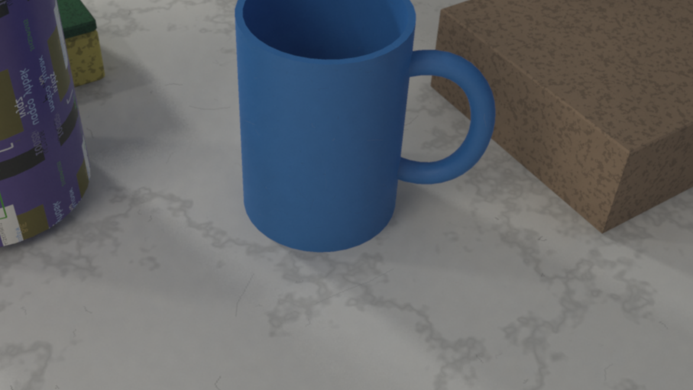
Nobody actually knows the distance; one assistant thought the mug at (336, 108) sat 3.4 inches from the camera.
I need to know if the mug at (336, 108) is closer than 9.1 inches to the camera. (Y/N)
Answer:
N
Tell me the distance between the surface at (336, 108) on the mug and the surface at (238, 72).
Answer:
1.8 inches
